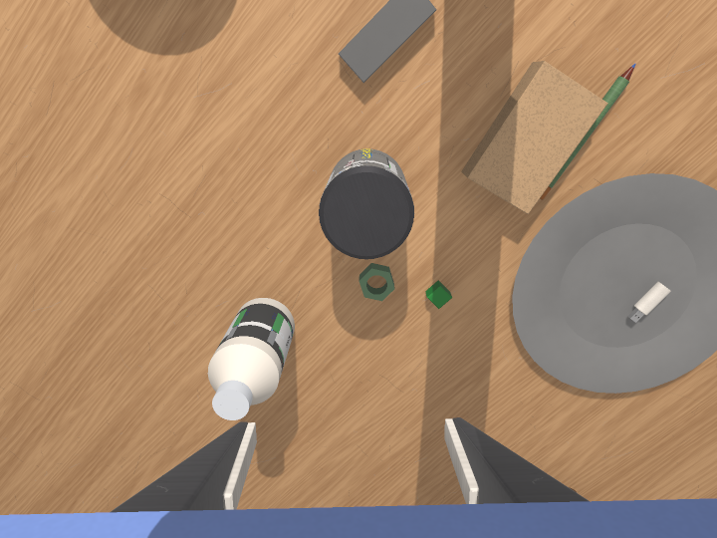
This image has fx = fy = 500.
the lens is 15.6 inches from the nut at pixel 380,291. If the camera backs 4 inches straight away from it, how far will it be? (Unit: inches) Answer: 19.6
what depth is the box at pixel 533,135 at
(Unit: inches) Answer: 13.2
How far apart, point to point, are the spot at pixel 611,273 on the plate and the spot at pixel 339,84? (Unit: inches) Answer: 9.9
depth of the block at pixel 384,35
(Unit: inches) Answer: 12.9
